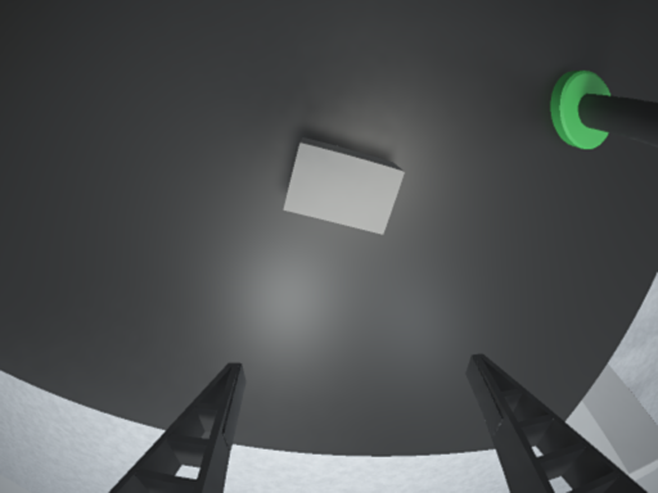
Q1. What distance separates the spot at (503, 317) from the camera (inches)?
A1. Roughly 16.1 inches.

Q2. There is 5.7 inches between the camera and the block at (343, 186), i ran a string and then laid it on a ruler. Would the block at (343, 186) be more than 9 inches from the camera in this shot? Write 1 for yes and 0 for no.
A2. 0

